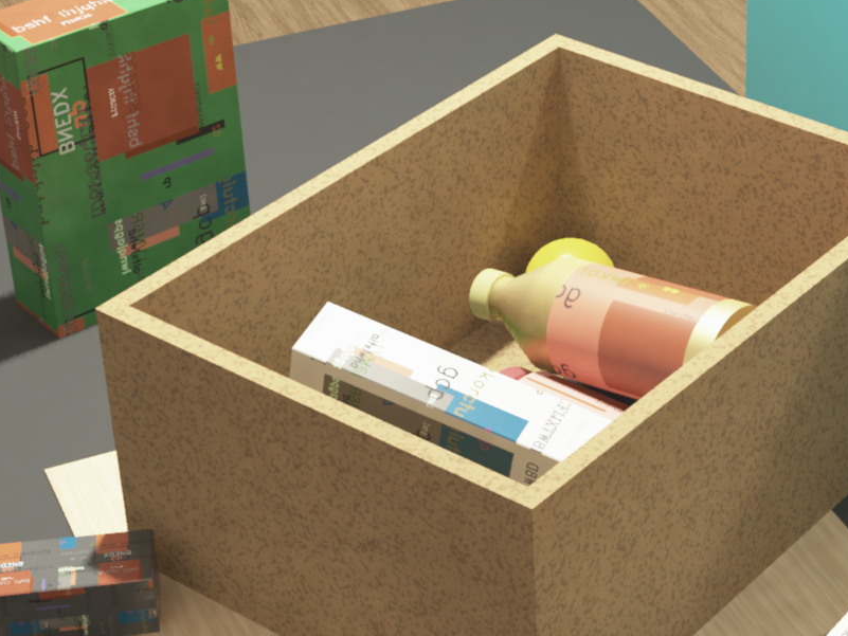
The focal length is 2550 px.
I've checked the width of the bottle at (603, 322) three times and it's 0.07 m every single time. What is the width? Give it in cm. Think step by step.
True span ~ 7.0 cm (as stated)
There's nothing to calculate: the width is 7.0 cm.
